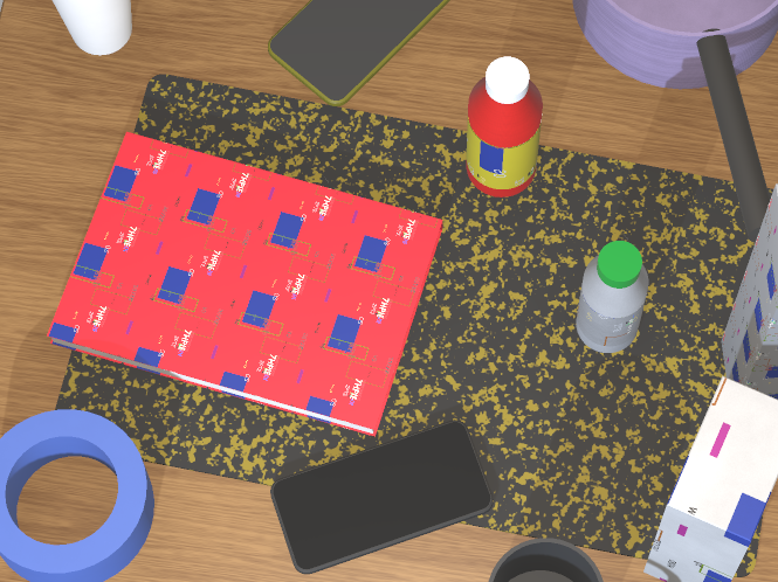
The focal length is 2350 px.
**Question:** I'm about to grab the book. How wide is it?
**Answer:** 17 centimeters

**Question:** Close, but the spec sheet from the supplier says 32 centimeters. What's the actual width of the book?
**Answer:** 32 centimeters

